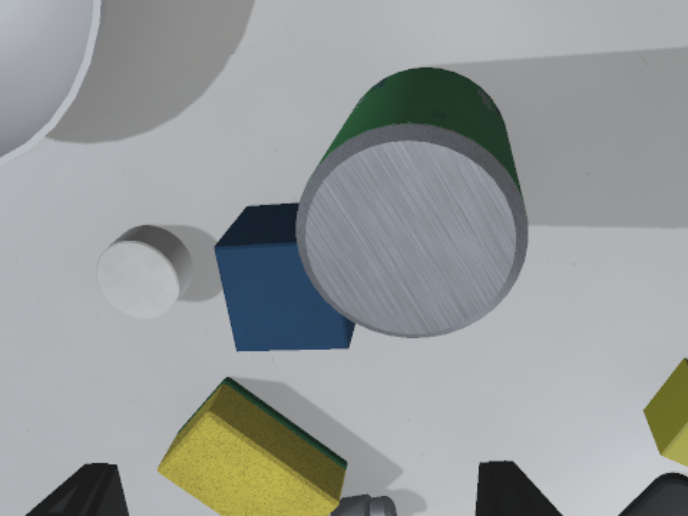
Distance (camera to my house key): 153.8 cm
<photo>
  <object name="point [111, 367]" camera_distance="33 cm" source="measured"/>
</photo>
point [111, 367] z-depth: 33 cm
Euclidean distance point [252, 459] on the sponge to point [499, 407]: 11.1 cm
